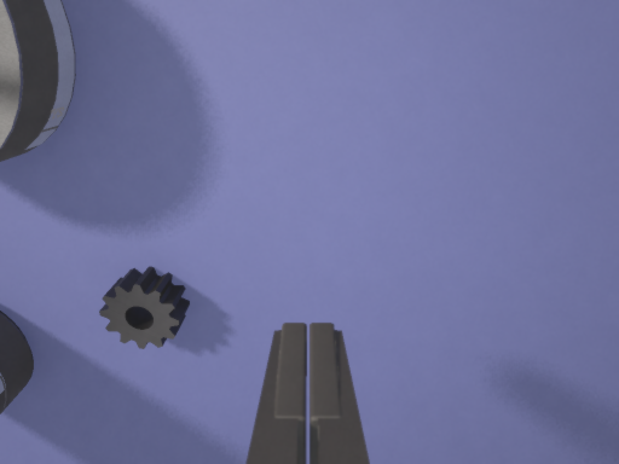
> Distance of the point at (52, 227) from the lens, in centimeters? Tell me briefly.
16.4 cm from the camera.
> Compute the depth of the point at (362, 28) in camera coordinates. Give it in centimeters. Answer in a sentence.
The point at (362, 28) sits about 12.9 cm away.
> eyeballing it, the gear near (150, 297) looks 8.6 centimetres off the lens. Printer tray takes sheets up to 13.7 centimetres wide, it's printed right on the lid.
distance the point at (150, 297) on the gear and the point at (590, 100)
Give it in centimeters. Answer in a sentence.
I get 17.8 cm.
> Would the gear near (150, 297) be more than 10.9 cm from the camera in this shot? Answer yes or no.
yes
